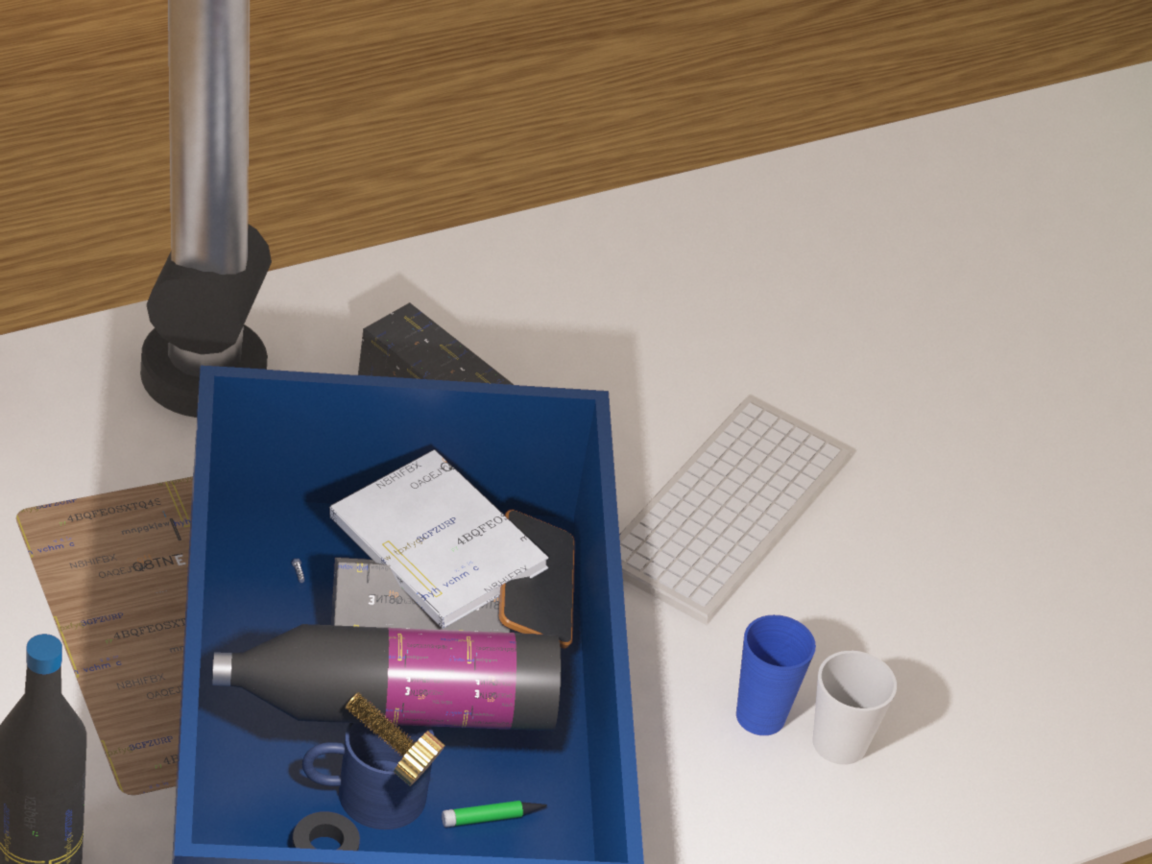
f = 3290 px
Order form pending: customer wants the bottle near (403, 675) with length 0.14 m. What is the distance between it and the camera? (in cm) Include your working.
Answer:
Real size ~ 31.2 cm
Opposite edges: (213, 668), (559, 683)
Apparent size = sqrt((559 - 213)**2 + (683 - 668)**2) = 346 px
Depth = focal length * real size / apparent size = 3290 * 31.2 / 346 = 296.7 cm
